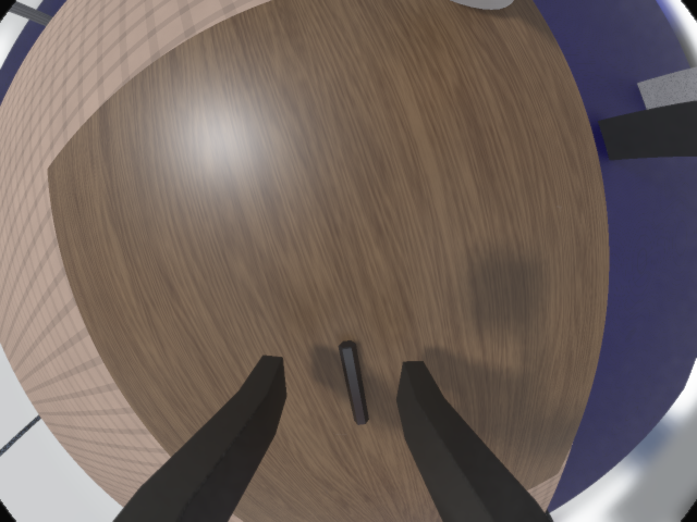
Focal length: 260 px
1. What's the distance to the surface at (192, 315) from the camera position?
13.5 cm.
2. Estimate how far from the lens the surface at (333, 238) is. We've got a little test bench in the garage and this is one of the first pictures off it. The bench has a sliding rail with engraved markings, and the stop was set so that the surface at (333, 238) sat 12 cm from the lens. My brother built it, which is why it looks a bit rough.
12 cm.
